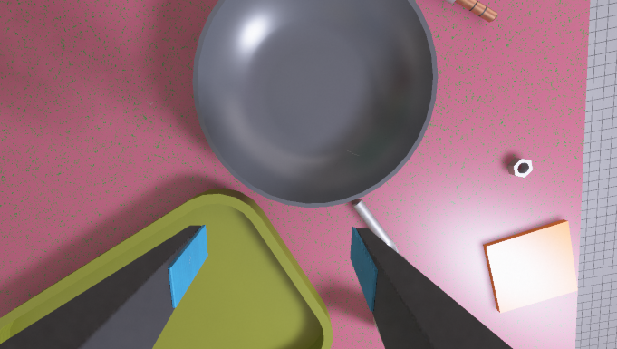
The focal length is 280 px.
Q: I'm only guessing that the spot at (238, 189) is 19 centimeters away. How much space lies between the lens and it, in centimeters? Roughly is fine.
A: 21 centimeters
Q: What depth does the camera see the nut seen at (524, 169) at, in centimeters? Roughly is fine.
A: 22 centimeters
